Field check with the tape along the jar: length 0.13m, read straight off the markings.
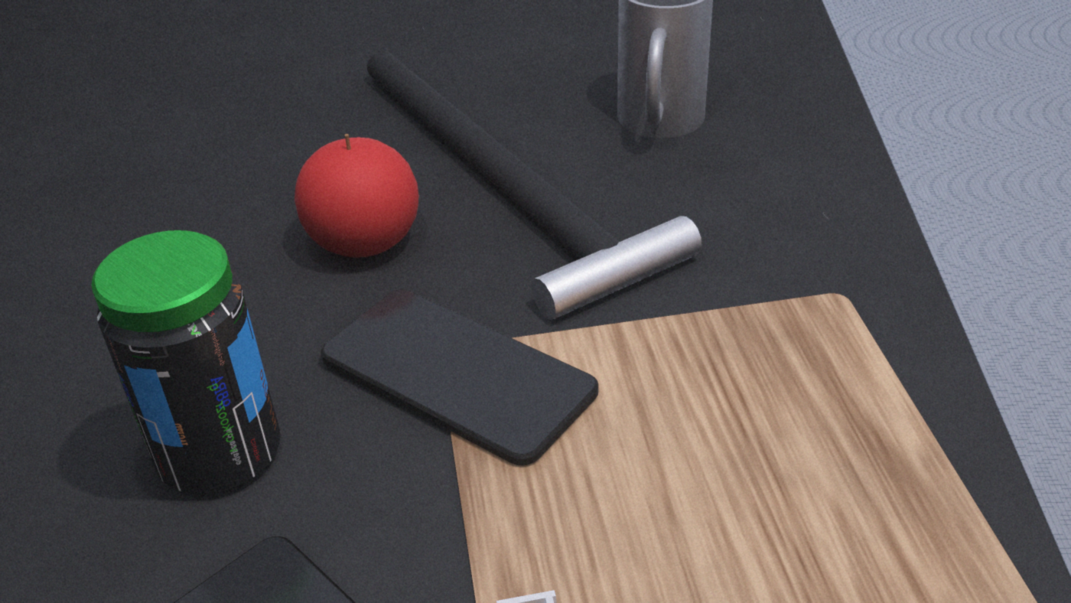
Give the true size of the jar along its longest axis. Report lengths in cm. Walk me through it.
Real span = 13.0 cm (as stated)
So the length is 13.0 cm.
